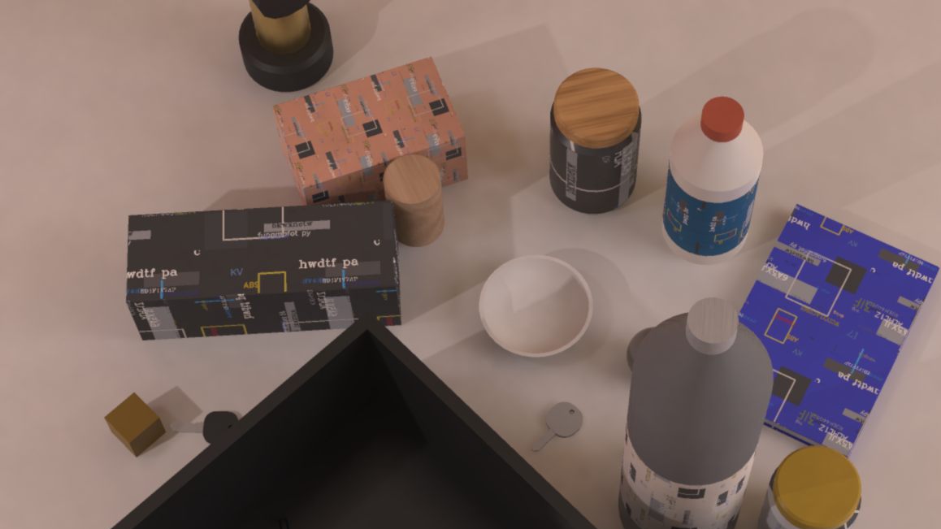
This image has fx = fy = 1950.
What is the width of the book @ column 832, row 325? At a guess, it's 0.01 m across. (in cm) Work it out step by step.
Distance ≈ 147.2 cm
Opposite edges: (748, 296), (892, 365)
Span in the image = sqrt((892 - 748)^2 + (365 - 296)^2) = 160 px
True span = distance * span in the image / focal length = 147.2 * 160 / 1950 = 12.1 cm
